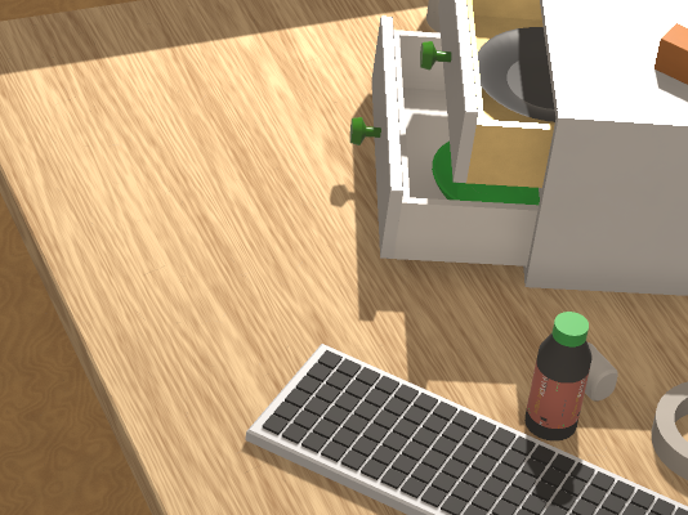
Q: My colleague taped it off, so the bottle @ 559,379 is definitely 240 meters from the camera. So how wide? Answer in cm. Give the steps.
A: 240 meters can't be right, so I'll go by the picture.
Depth ≈ 223.8 cm
Endpoints: (535, 370), (587, 381)
Size in the image = √((587 − 535)² + (381 − 370)²) = 53 px
Focal length ≈ 2600 px
Actual size = depth × size in the image / focal length = 223.8 × 53 / 2600 = 4.6 cm
